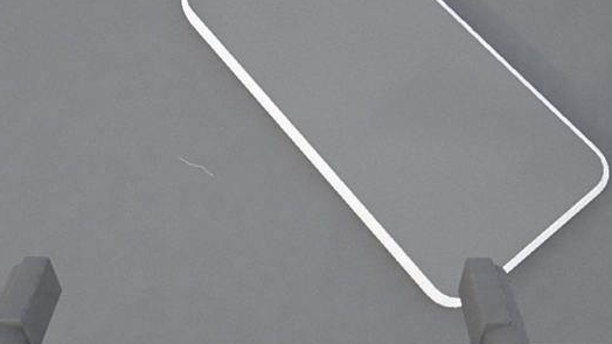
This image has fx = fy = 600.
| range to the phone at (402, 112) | 20.3 cm |
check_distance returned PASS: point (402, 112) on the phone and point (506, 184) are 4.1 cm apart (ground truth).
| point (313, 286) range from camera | 19.6 cm |
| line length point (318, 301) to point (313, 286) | 0.5 cm |
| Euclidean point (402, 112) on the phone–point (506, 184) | 4.1 cm |
